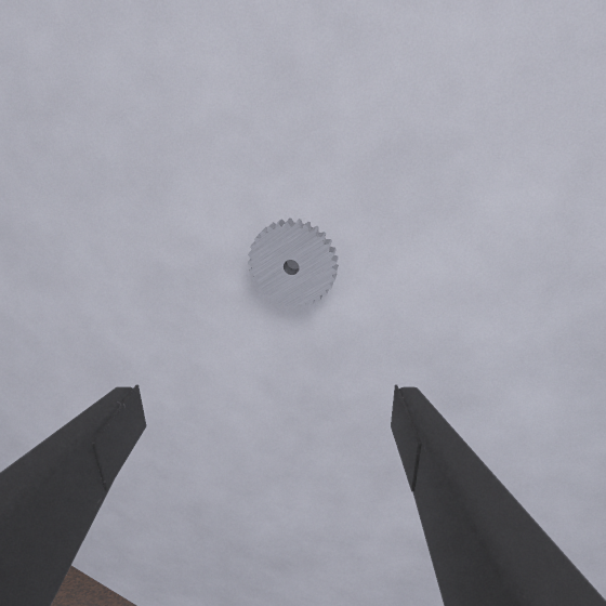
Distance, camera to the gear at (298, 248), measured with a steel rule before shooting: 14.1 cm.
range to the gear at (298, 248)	14.1 cm
